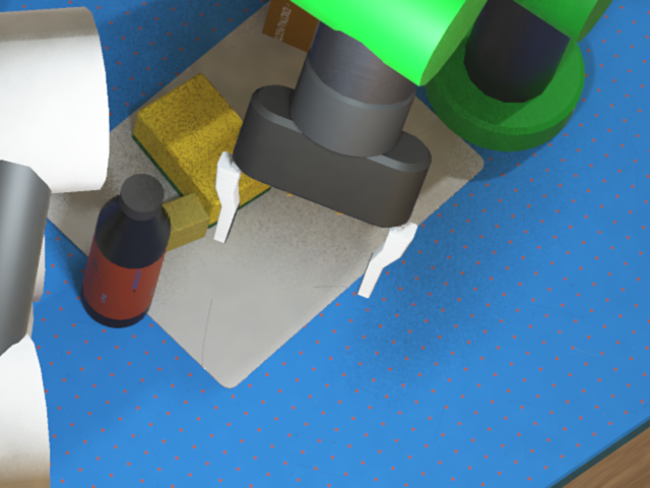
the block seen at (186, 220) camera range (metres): 2.7
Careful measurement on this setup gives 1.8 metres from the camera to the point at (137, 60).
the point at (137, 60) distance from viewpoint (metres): 1.8
